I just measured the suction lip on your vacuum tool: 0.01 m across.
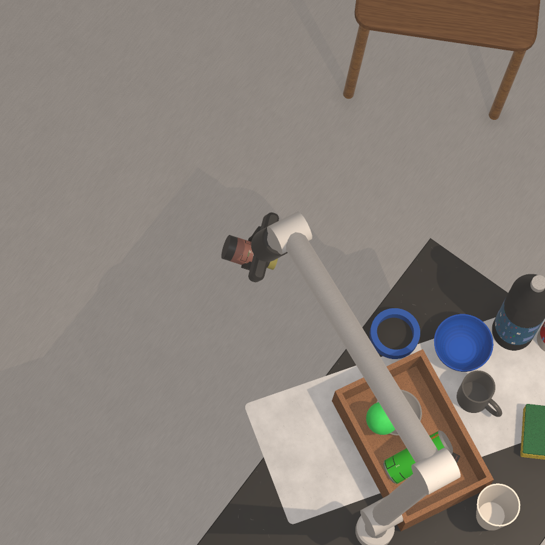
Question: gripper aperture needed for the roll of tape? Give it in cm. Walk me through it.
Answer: Distance ≈ 462.8 cm
Endpoints: (372, 325), (418, 342)
Size in pixels = √((418 - 372)² + (342 - 325)²) = 49 px
Focal length ≈ 2270 px
Actual size = distance × size in pixels / focal length = 462.8 × 49 / 2270 = 10.0 cm
